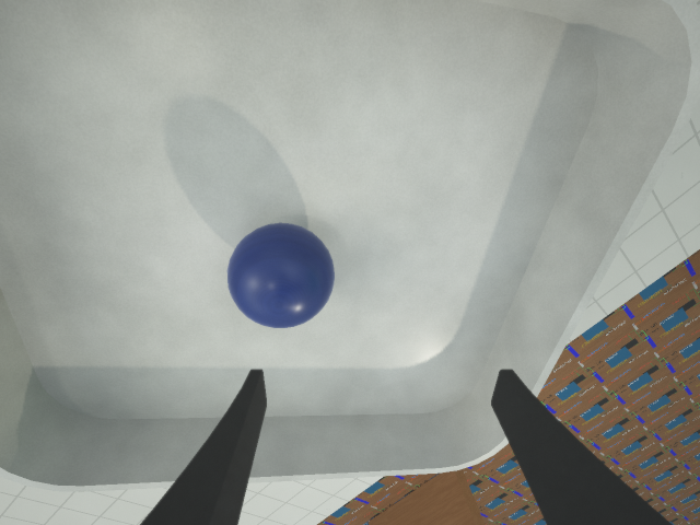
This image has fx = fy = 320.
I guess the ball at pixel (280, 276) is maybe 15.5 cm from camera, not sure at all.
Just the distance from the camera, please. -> 11.4 cm
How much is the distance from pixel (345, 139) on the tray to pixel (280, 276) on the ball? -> 6.3 cm
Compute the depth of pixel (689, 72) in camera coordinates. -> 10.3 cm
